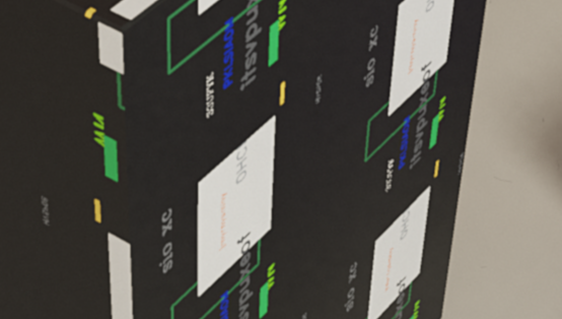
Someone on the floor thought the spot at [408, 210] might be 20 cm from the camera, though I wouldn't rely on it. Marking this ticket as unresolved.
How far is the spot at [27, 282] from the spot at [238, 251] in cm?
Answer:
5 cm.
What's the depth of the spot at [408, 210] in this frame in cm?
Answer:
52 cm.
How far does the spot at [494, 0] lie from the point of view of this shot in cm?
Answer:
73 cm.
